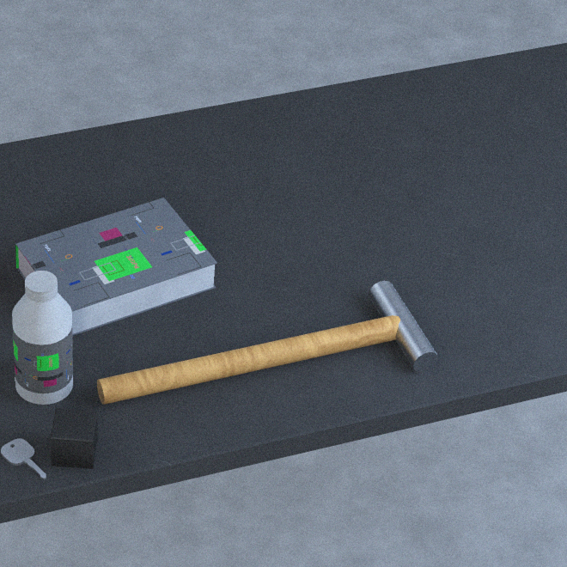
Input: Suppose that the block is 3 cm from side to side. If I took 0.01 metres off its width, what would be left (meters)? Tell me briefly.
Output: That comes to 0.02 metres.
